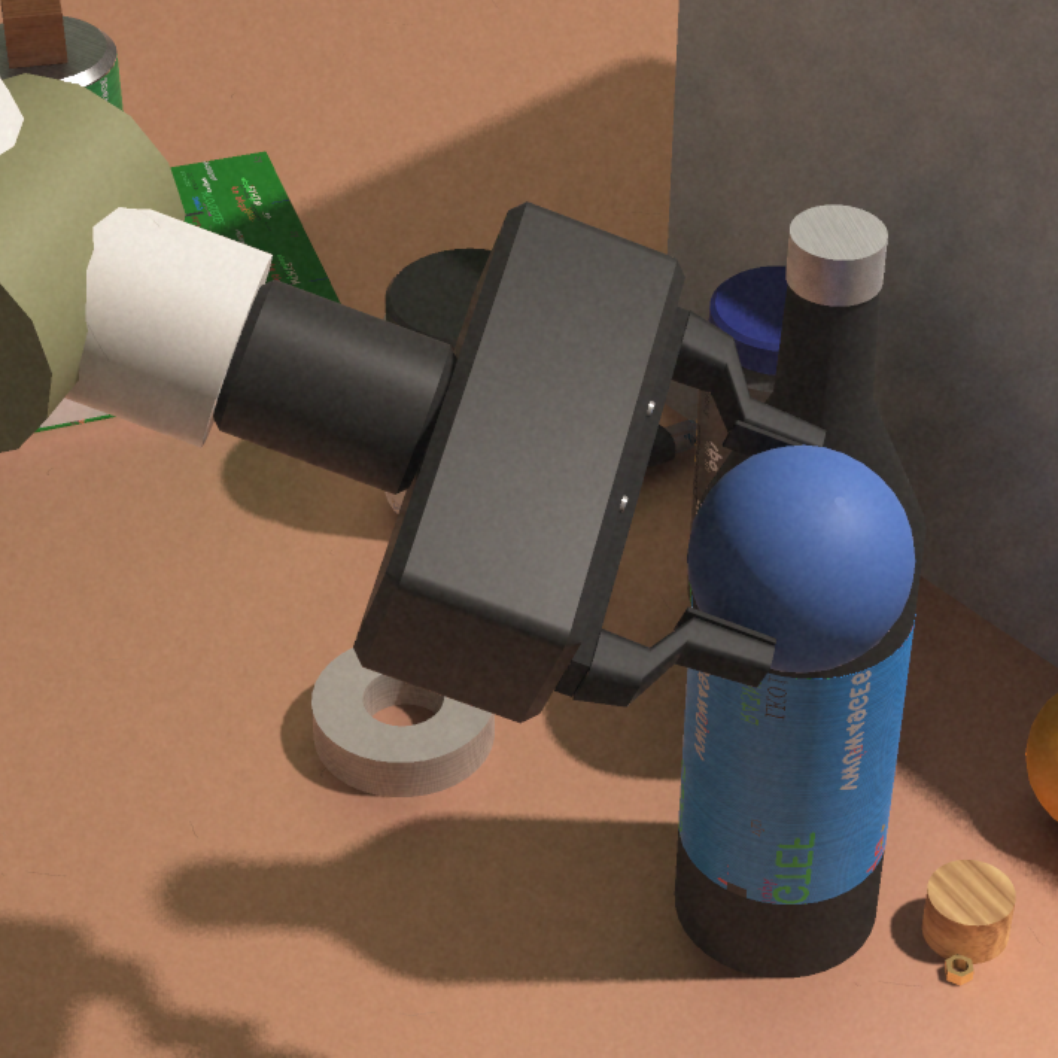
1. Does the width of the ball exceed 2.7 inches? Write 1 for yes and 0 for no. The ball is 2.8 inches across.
1
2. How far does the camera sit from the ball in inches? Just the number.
33.5
